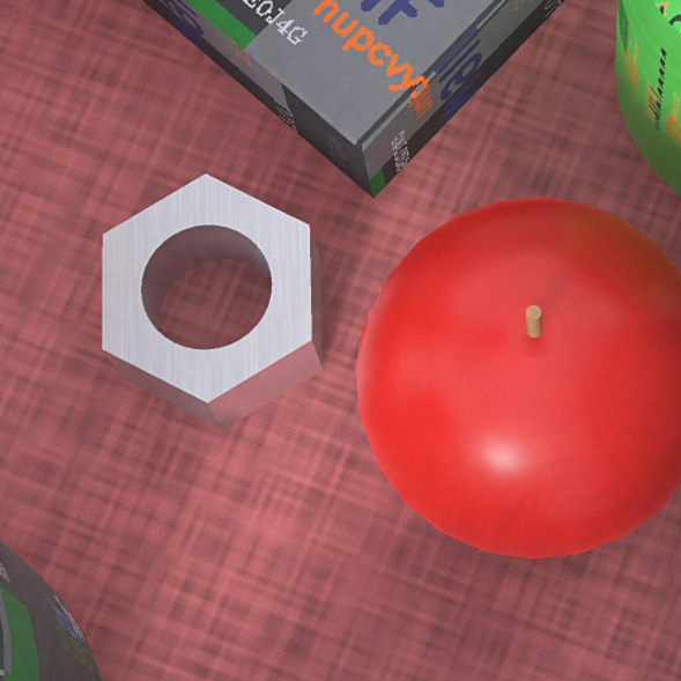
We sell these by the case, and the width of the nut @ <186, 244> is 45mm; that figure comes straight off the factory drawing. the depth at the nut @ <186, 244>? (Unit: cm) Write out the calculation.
Physical size ≈ 4.5 cm (your figure)
Edge pixels: (111, 362), (314, 241)
Size in the image = √((314 − 111)² + (362 − 241)²) = 236 px
Focal length ≈ 2400 px
Distance from the camera = focal length × physical size / size in the image = 2400 × 4.5 / 236 = 45.8 cm
